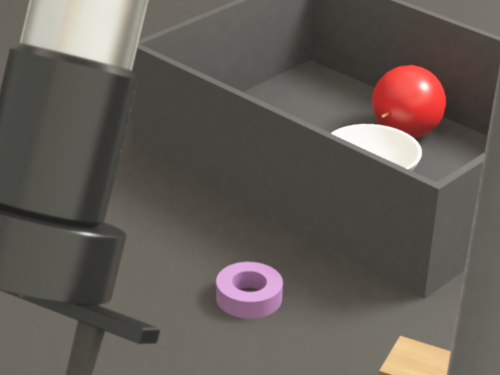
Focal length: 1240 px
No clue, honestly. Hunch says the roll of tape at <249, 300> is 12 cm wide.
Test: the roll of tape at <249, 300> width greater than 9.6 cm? no
